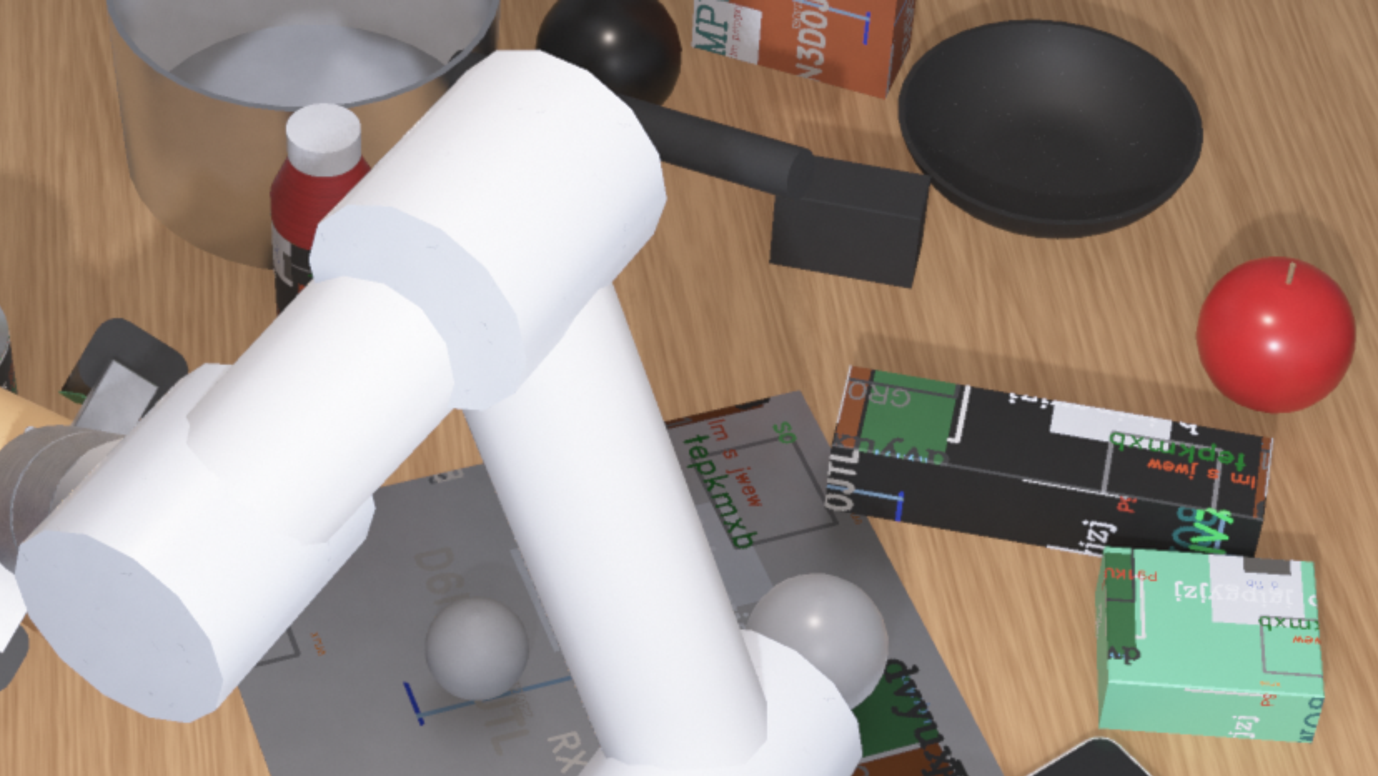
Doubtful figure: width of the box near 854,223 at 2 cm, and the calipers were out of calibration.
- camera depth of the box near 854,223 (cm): 155
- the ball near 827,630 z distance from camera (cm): 137
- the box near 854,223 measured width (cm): 7
